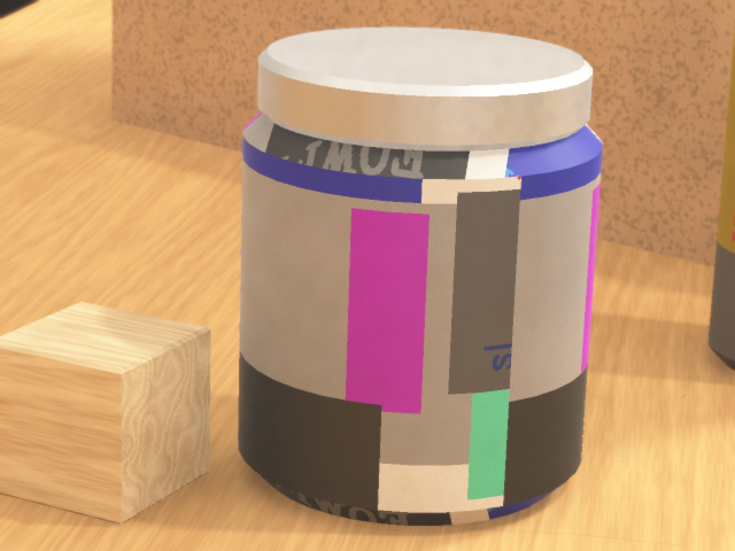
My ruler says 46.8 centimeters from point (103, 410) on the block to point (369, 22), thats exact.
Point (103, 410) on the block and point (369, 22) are 46.8 centimeters apart.
